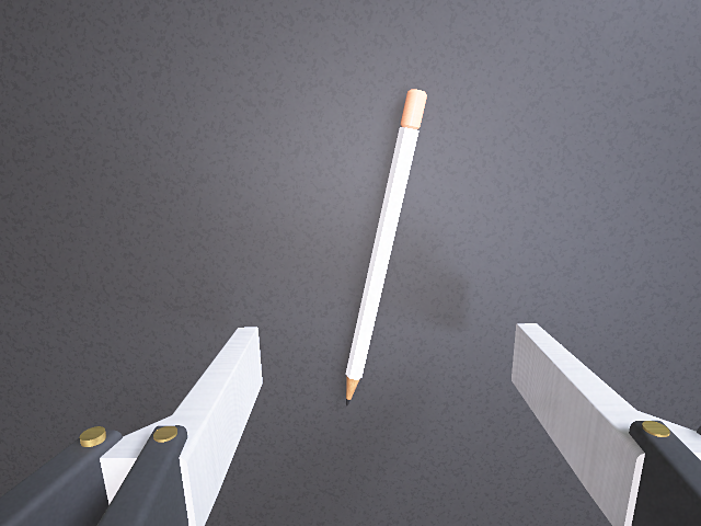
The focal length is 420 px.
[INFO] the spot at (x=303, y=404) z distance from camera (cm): 19.3
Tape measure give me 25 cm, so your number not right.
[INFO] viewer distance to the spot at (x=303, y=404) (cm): 25
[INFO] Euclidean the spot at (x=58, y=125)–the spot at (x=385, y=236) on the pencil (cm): 17.5
